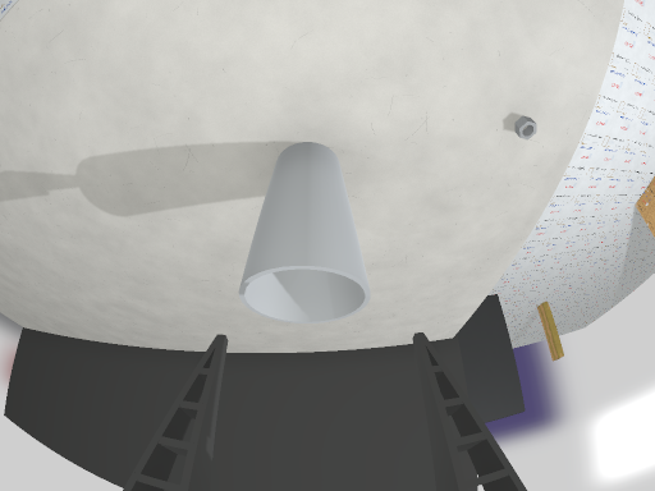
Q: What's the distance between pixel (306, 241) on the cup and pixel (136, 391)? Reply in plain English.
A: About 79.2 cm apart.
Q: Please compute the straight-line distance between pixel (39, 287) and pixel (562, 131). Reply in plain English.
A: Straight line: 86.2 cm.
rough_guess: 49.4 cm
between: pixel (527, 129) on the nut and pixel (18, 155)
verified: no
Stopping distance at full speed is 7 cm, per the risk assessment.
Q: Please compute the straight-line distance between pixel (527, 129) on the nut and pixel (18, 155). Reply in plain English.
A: My estimate is 47 cm.
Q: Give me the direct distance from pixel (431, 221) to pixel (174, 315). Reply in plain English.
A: Somewhere around 44.5 cm.
